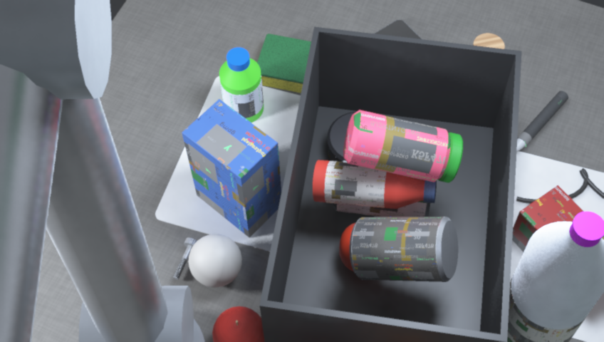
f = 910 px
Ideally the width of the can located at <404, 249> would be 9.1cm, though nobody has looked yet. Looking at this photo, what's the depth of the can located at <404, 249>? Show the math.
True size ≈ 7.1 cm
Endpoints: (403, 217), (403, 280)
Size in pixels = 280 - 217 = 63 px
Distance from the camera = focal length × true size / size in pixels = 910 × 7.1 / 63 = 102.6 cm
